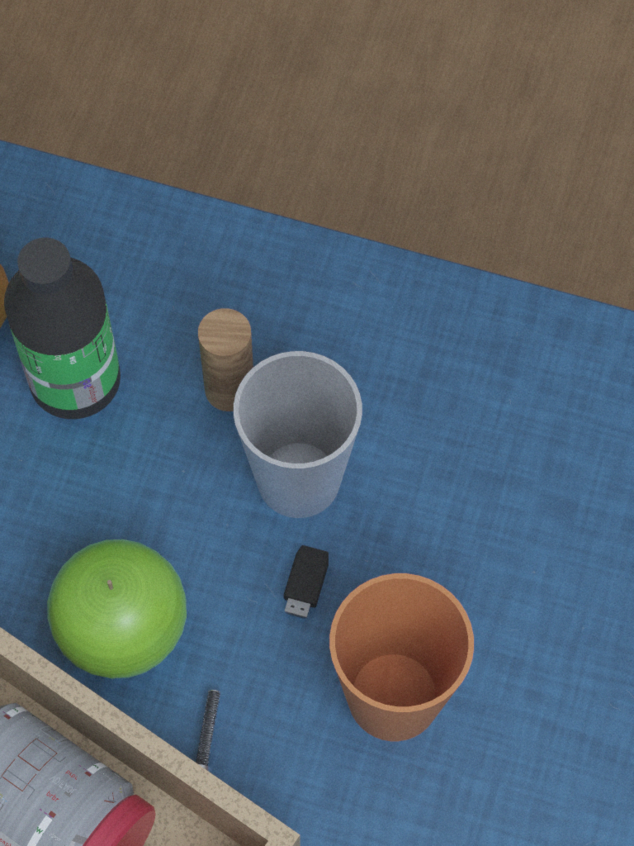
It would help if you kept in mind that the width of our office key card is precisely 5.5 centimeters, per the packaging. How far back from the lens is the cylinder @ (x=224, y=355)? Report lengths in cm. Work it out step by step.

True size ≈ 3.1 cm
Opposite edges: (201, 362), (251, 357)
Size in pixels = √((251 - 201)² + (362 - 357)²) = 50 px
Focal length ≈ 1890 px
Depth = focal length × true size / size in pixels = 1890 × 3.1 / 50 = 117.2 cm
